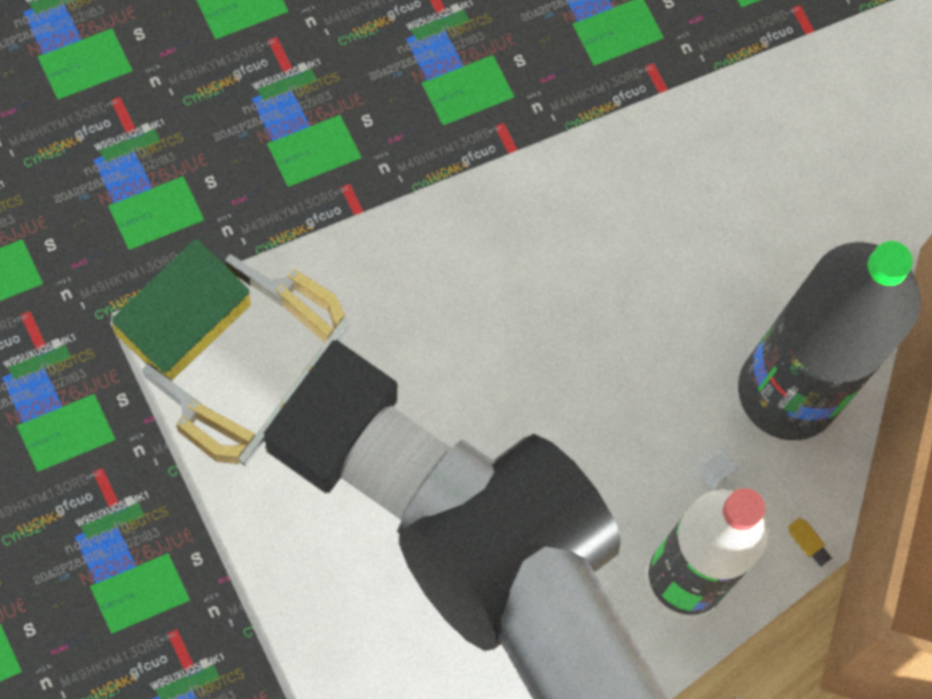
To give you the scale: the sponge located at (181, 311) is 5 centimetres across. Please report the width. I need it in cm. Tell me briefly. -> That's given as 5 centimetres.
